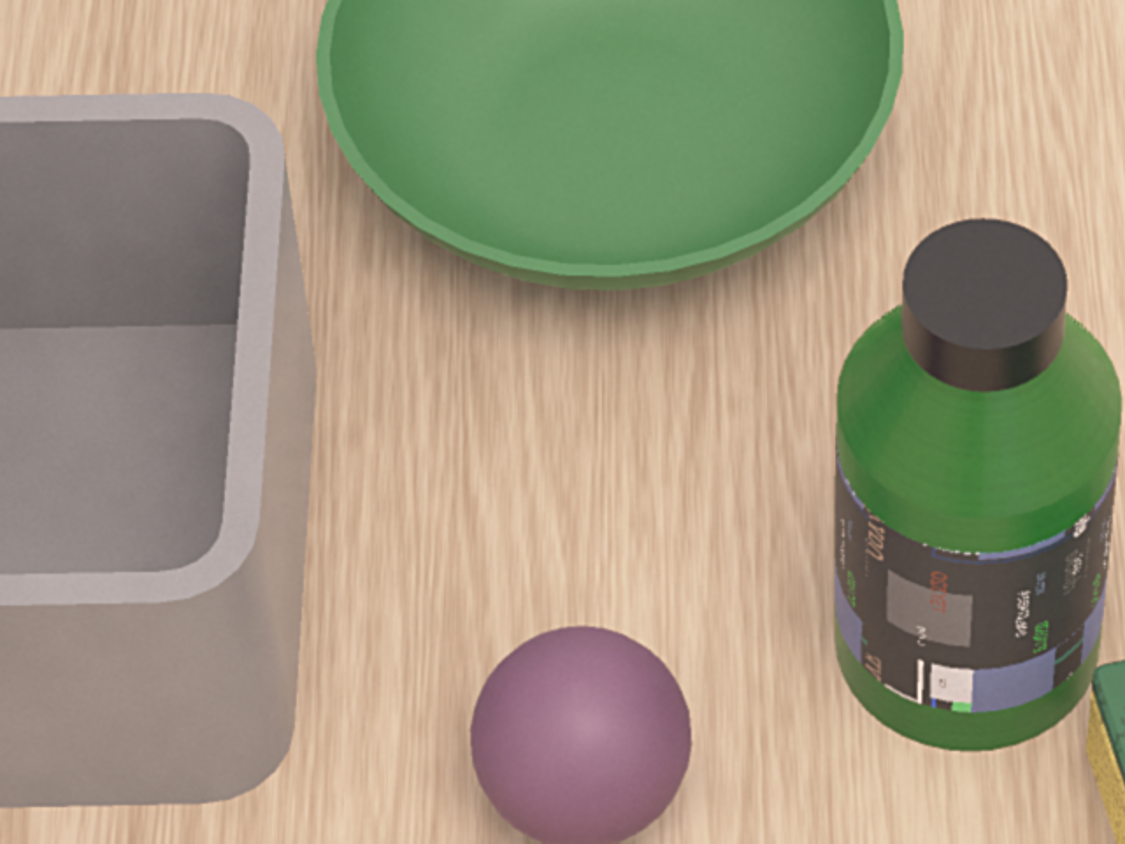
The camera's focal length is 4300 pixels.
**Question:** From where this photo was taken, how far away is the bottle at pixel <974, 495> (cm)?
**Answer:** roughly 78.8 cm

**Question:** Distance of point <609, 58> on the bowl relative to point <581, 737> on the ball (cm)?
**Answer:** roughly 20.2 cm

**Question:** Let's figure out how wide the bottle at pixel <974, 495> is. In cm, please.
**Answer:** roughly 5.2 cm

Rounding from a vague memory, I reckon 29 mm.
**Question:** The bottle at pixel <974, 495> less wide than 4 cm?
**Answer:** no

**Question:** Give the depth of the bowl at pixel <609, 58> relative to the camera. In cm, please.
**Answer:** roughly 96.3 cm

